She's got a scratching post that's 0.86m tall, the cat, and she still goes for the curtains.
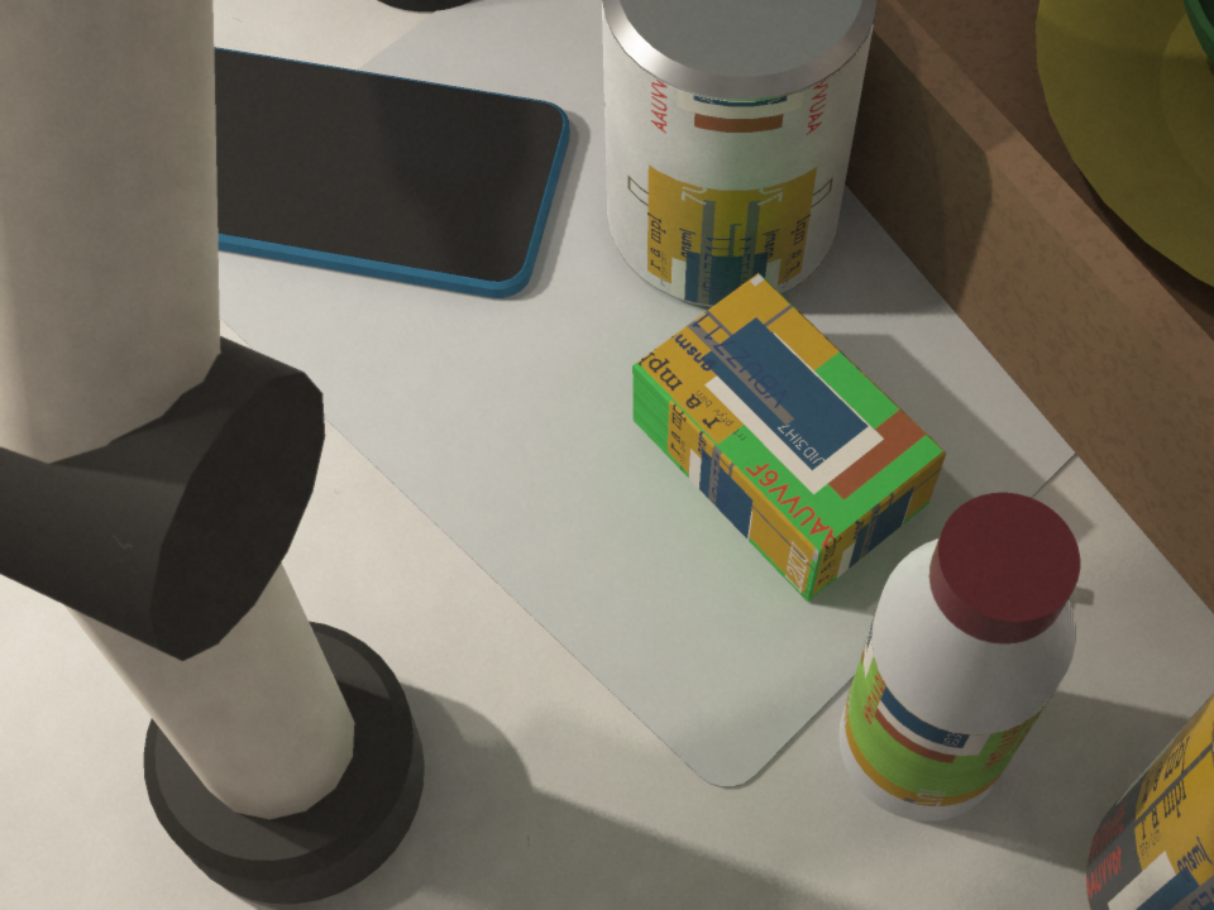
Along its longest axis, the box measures 0.08m.
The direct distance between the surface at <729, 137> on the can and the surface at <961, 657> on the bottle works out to 0.16m.
